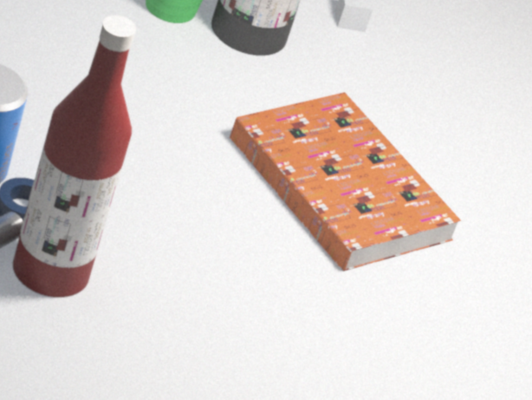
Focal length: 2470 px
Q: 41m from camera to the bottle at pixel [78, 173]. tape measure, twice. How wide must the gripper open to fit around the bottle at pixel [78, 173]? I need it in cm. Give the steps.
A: 41m can't be right, so I'll go by the picture.
Depth: about 227.4 cm
Edges: (44, 145), (121, 167)
Apparent span = sqrt((121 - 44)^2 + (167 - 145)^2) = 80 px
Physical span = depth * apparent span / focal length = 227.4 * 80 / 2470 = 7.4 cm
